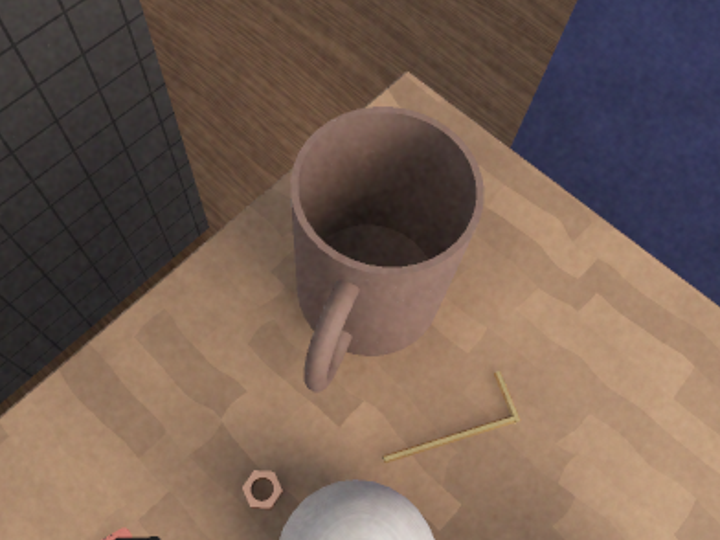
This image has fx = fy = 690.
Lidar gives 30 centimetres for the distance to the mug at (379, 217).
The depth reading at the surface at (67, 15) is 51.2 centimetres.
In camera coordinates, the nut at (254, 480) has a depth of 25.6 centimetres.
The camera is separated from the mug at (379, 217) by 30 centimetres.
